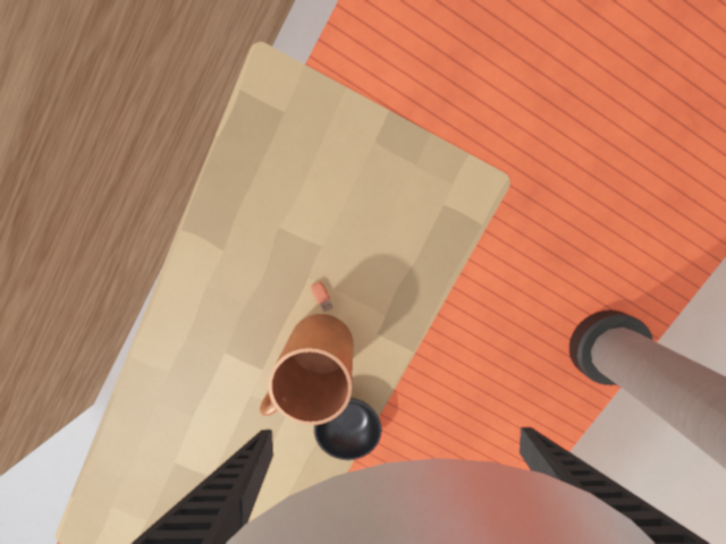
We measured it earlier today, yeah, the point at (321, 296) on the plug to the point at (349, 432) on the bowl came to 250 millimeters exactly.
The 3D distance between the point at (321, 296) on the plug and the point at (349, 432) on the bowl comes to 250 millimeters.
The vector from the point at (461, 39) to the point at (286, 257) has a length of 408 millimeters.
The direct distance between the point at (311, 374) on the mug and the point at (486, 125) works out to 474 millimeters.
